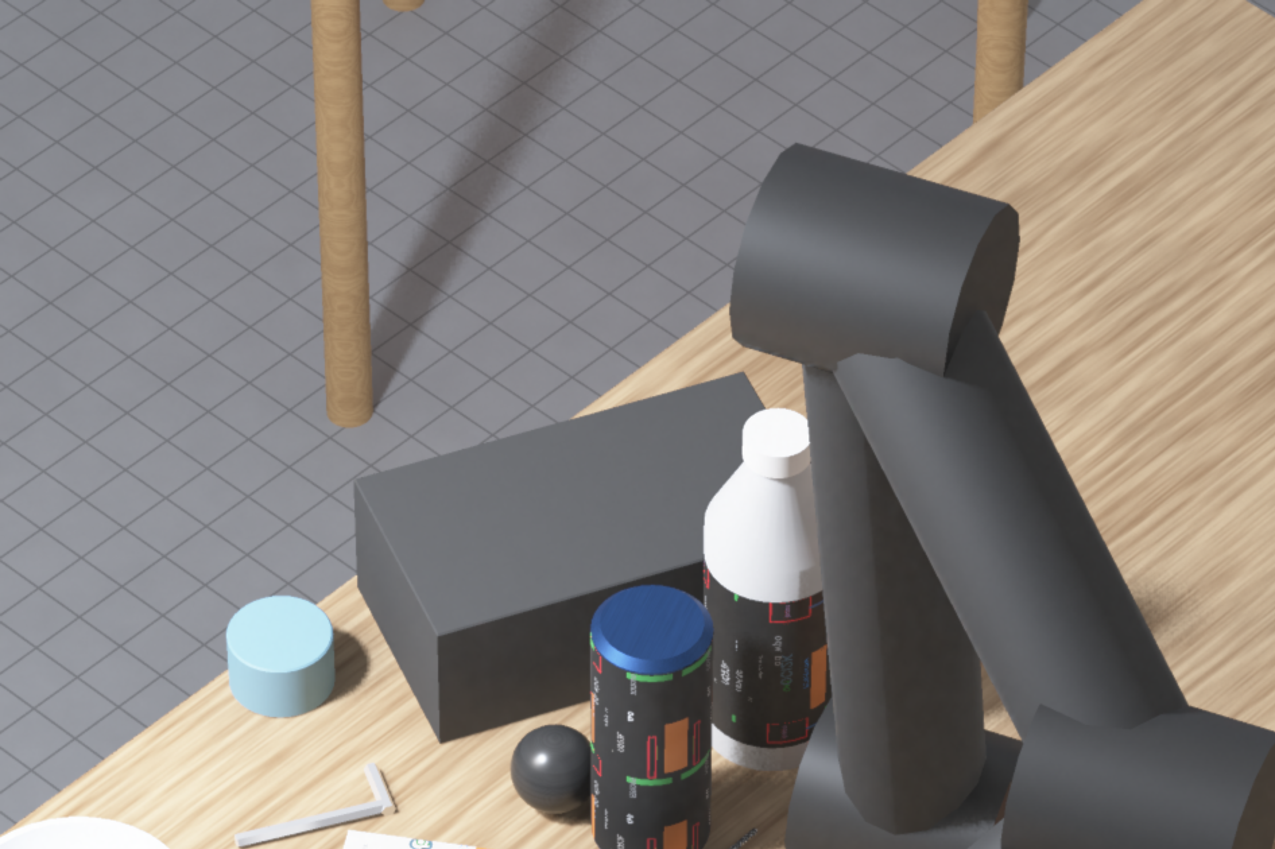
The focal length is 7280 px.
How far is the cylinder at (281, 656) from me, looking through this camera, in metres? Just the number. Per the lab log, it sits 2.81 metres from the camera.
2.81
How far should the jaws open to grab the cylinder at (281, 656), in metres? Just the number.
0.04
